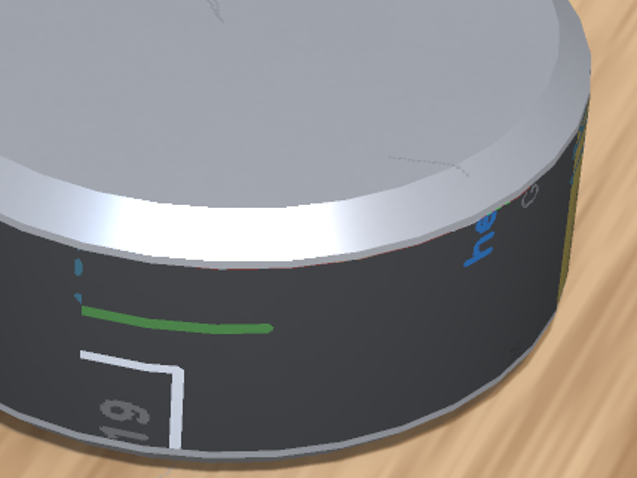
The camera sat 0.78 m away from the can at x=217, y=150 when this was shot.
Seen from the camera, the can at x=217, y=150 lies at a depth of 0.78 m.
